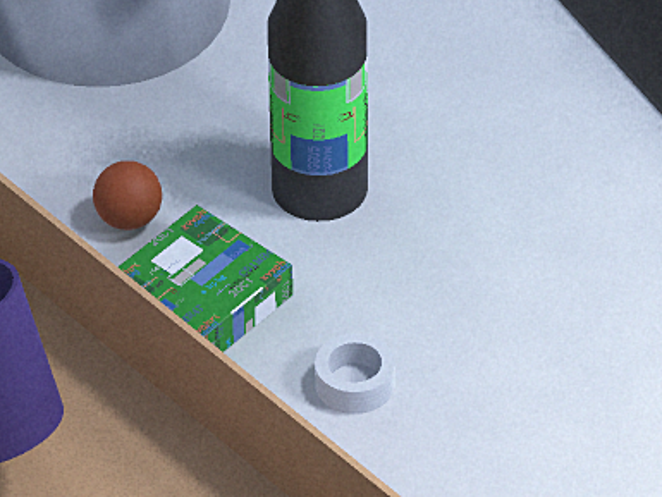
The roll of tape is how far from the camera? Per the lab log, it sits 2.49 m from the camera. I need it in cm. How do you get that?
Depth = 249.0 cm (as stated)
Answer: 249.0 cm
